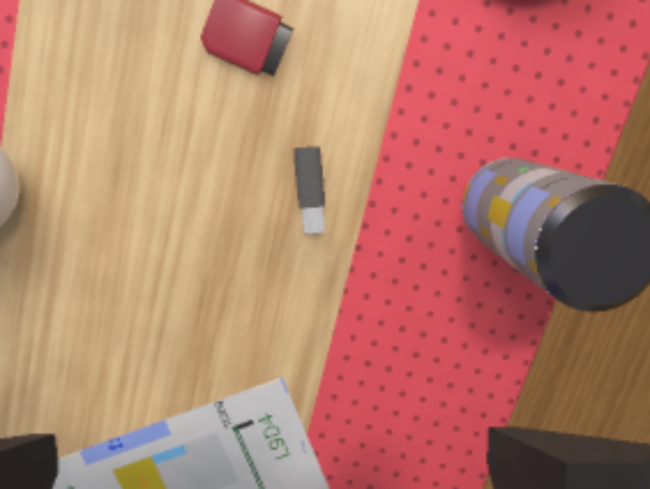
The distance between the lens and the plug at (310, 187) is 38.8 centimeters.
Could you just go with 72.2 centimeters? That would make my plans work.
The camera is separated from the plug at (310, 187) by 38.8 centimeters.
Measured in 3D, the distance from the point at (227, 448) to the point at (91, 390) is 9.2 centimeters.
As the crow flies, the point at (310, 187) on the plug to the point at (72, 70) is 14.5 centimeters.
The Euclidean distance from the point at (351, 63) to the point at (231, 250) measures 12.6 centimeters.
